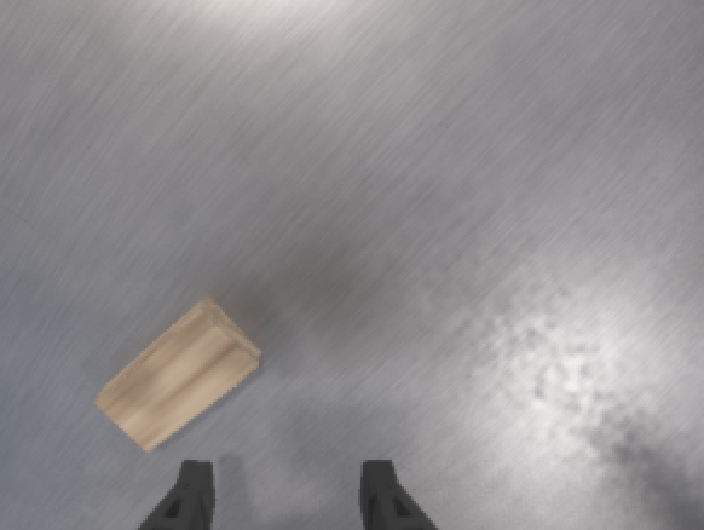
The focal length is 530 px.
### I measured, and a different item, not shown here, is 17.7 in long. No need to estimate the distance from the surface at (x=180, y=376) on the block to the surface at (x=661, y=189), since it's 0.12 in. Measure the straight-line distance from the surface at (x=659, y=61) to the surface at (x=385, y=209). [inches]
Roughly 4.5 in

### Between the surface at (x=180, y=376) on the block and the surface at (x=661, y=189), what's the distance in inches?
About 7.1 in, going by the photo. Is 0.12 in a typo?

